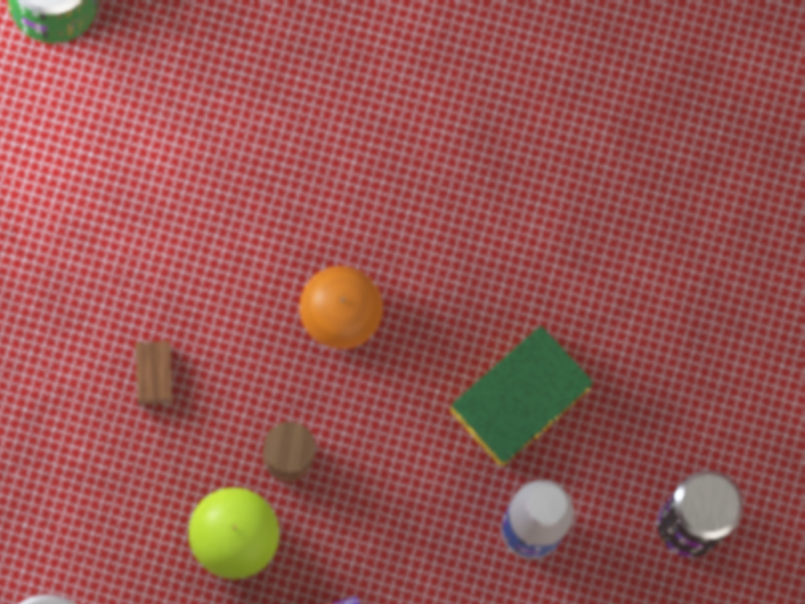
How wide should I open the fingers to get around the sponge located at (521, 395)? Approx. 0.06 meters.
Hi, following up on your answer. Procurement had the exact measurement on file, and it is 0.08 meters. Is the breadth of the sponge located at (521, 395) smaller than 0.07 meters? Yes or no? No.
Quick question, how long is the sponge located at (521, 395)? Approx. 0.12 meters.
